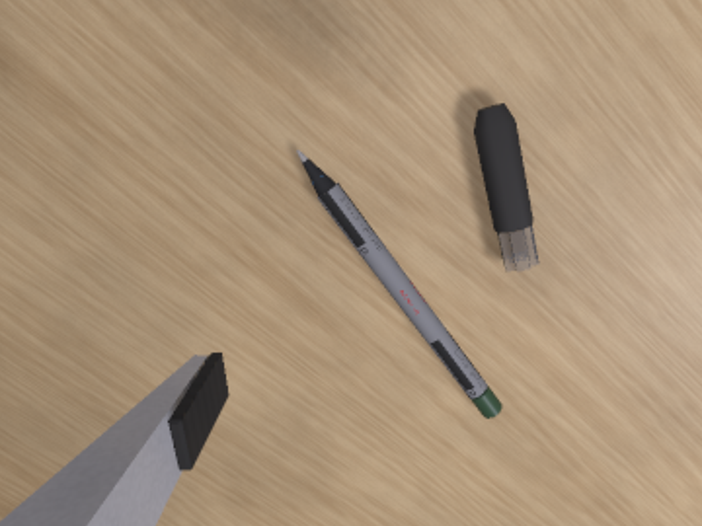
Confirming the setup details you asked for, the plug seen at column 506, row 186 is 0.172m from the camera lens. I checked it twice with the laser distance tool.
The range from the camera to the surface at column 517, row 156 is 0.169m.
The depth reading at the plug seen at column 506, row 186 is 0.172m.
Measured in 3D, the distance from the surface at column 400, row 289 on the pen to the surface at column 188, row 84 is 0.098m.
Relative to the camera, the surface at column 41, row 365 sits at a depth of 0.231m.
